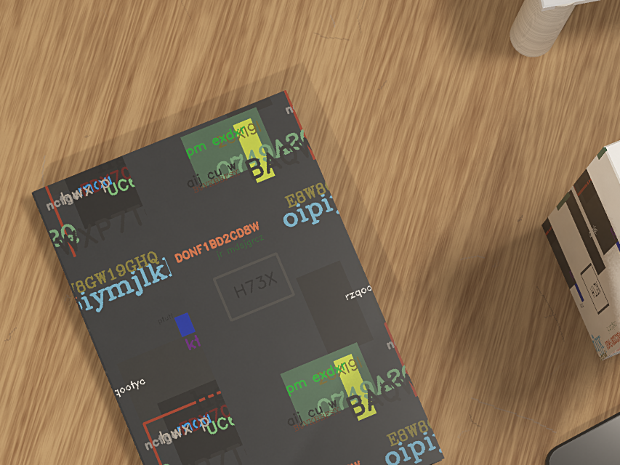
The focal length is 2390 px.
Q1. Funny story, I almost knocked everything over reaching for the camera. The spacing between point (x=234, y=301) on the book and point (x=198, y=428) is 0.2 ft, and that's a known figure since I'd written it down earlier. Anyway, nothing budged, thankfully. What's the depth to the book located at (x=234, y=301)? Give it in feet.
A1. 3.6 ft

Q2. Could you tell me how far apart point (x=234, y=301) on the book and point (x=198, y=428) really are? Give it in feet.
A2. 0.2 ft

